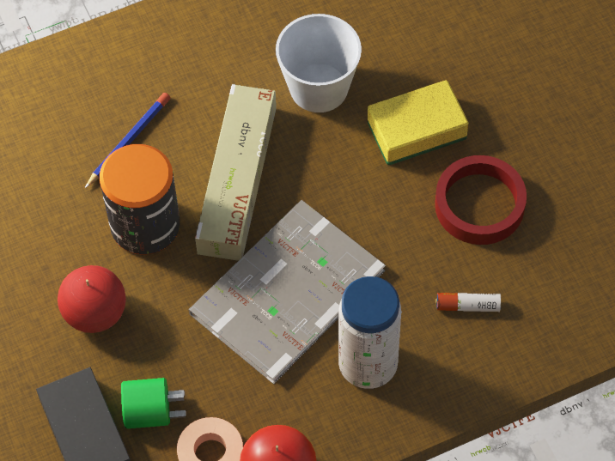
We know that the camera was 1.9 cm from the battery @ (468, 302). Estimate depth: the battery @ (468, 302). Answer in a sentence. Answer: That 1.9 cm doesn't fit this picture. I'd estimate 1.95m.
